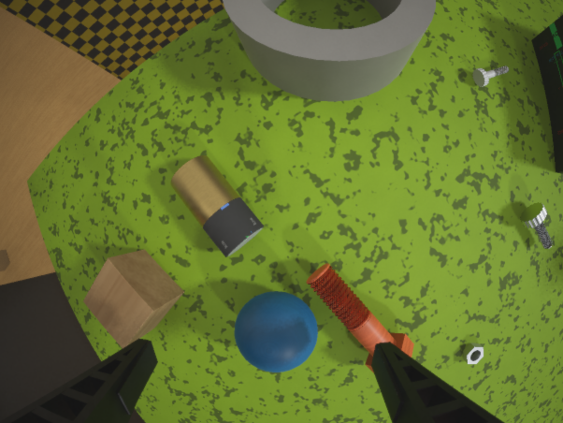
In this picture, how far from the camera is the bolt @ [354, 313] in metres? ~0.133 metres.
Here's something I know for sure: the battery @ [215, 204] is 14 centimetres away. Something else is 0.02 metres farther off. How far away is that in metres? 0.16 metres.
